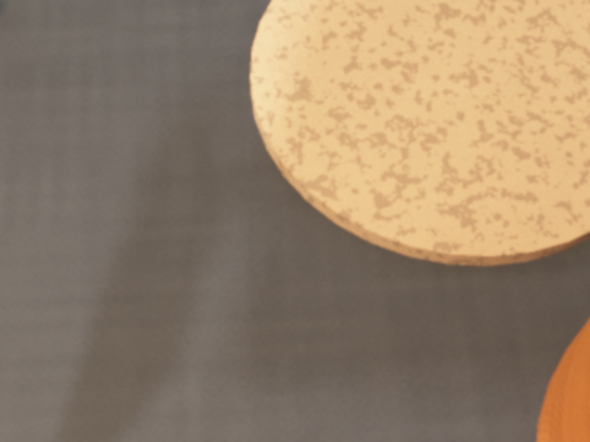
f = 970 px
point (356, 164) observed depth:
196 mm
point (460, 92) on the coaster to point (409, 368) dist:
62 mm
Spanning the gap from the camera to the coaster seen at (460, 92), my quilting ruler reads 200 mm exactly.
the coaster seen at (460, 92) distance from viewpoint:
200 mm
